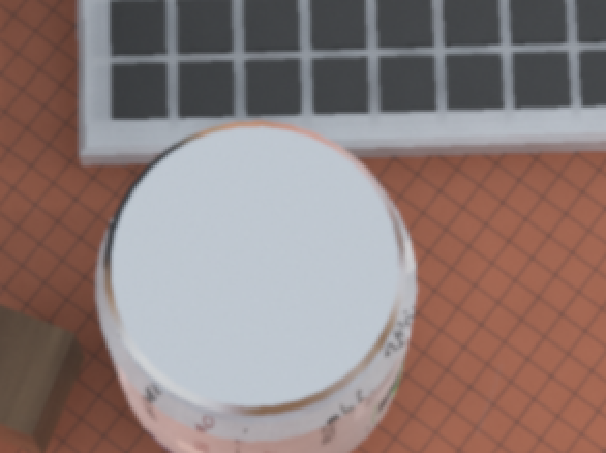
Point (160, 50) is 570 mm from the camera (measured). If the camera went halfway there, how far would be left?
285 mm
